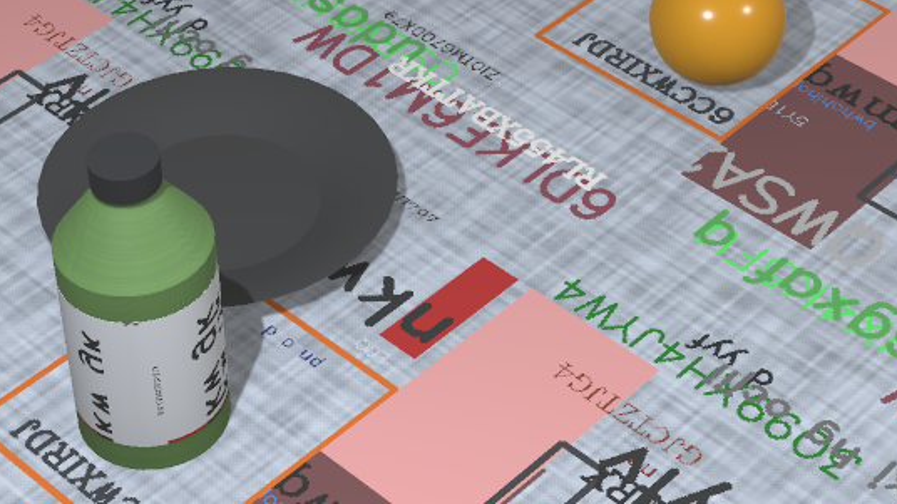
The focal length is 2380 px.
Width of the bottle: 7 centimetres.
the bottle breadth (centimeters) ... 7
